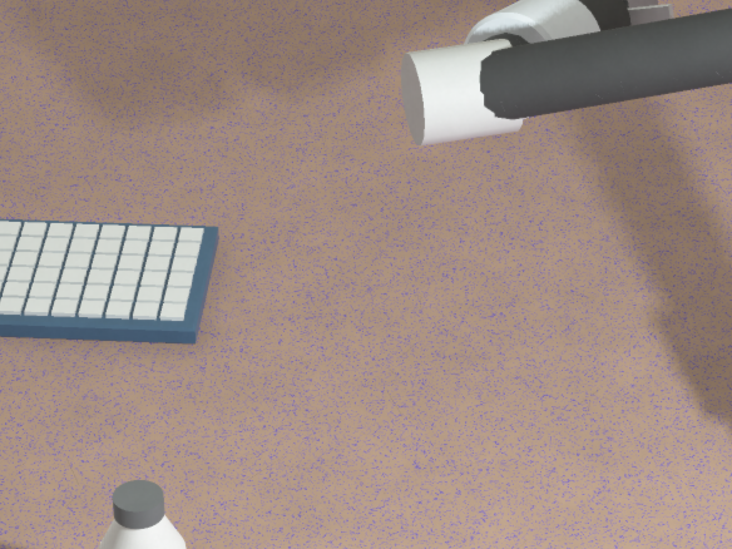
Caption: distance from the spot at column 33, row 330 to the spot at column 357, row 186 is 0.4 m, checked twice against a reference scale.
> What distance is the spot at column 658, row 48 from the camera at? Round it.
That's 2.6 m.
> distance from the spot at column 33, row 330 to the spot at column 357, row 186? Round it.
From what you told me, 0.4 m.
